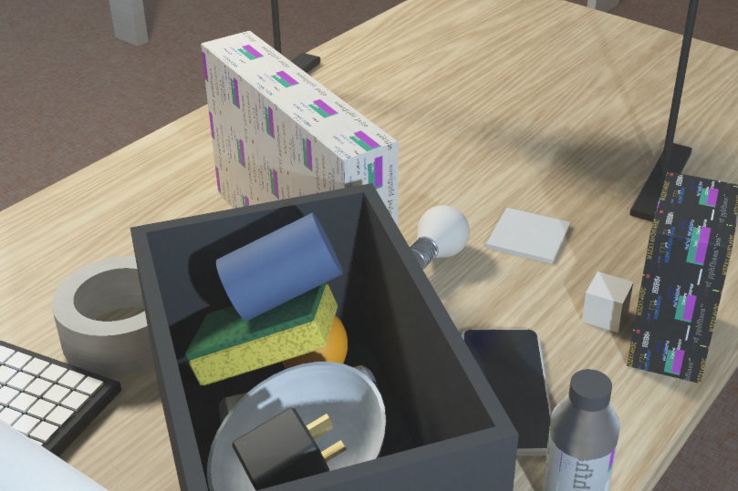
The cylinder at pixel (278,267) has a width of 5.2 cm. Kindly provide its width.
The cylinder at pixel (278,267) has a width of 5.2 cm.
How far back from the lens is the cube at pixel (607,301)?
Measured from the camera, the cube at pixel (607,301) is 96.3 cm away.
